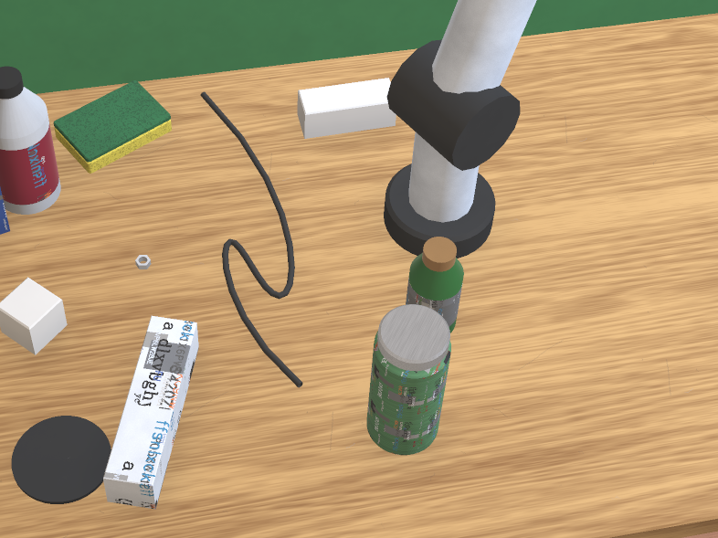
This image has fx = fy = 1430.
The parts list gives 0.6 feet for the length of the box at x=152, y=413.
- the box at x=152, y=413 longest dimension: 0.6 feet.
